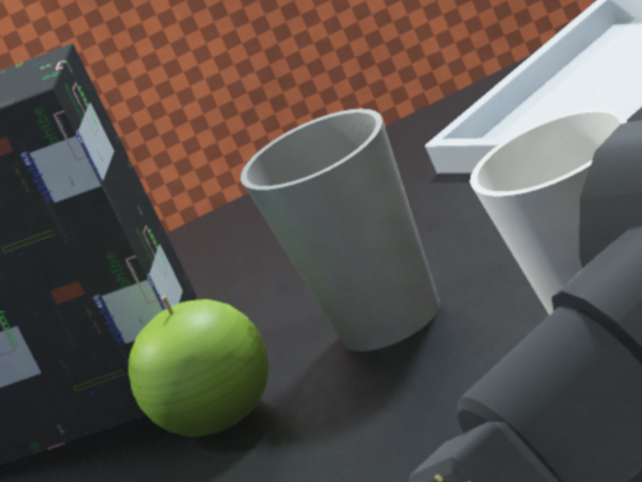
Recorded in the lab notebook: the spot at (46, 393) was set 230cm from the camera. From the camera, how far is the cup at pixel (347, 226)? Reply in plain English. It's 218.9cm away.
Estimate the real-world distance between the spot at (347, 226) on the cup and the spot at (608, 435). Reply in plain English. Straight line: 77.3cm.
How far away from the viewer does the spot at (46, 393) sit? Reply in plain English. Based on your figure, 230cm.
